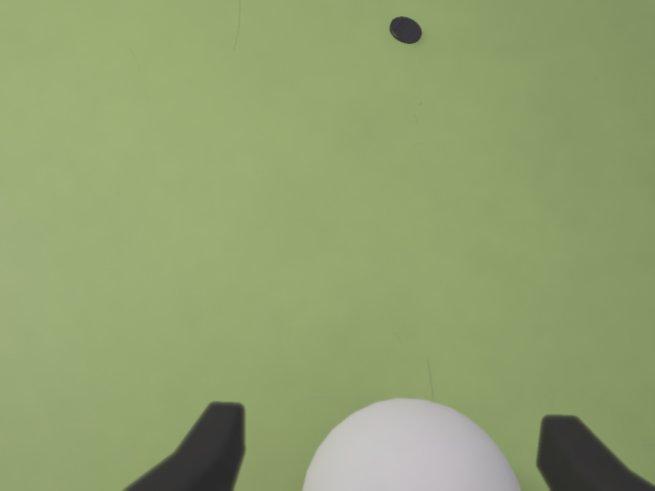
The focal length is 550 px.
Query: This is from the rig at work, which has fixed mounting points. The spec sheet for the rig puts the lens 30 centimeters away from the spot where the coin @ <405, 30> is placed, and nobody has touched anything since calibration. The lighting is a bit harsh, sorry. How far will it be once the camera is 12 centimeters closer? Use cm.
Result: 18 centimeters
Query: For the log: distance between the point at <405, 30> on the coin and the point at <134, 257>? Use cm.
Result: Roughly 19.1 centimeters
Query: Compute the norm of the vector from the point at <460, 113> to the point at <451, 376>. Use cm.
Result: Roughly 13.9 centimeters
